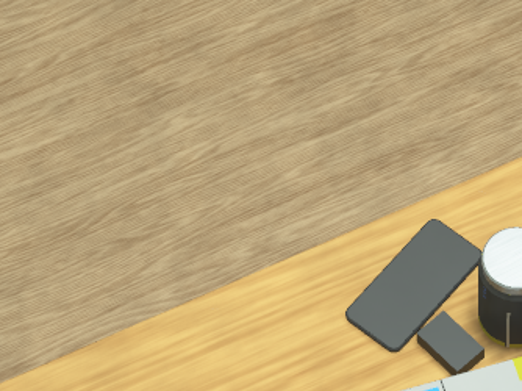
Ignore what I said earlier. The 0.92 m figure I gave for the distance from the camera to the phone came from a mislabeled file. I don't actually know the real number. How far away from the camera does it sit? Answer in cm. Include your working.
Actual size ≈ 6.7 cm
Edges: (390, 263), (438, 307)
Size in the image = √((438 - 390)² + (307 - 263)²) = 65 px
Focal length ≈ 3590 px
Distance from the camera = focal length × actual size / size in the image = 3590 × 6.7 / 65 = 370.0 cm
